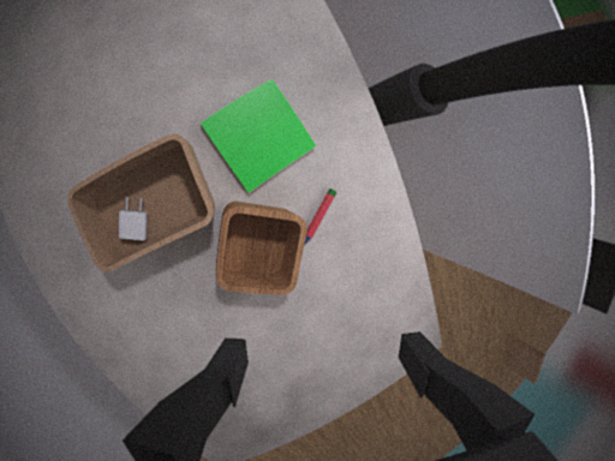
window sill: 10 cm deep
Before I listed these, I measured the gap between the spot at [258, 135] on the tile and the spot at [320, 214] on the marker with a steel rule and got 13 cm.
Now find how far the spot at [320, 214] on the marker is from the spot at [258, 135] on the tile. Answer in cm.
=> 13
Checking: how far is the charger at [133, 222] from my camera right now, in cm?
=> 28
